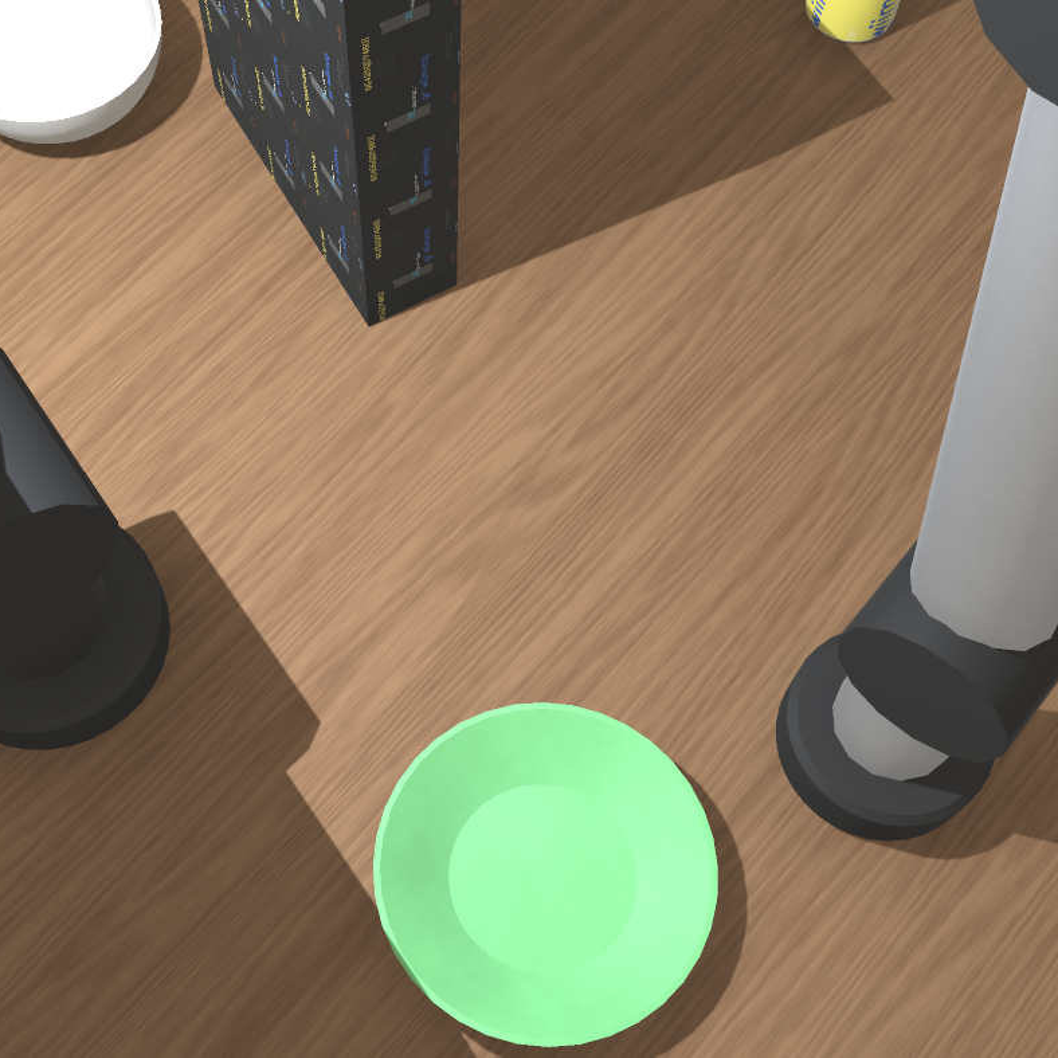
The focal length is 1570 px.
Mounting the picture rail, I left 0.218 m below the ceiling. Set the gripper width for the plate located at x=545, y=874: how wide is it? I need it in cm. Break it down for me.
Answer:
Depth ≈ 70.6 cm
Endpoints: (422, 751), (667, 996)
Size in the image = sqrt((667 - 422)^2 + (996 - 751)^2) = 346 px
True size = depth * size in the image / focal length = 70.6 * 346 / 1570 = 15.6 cm
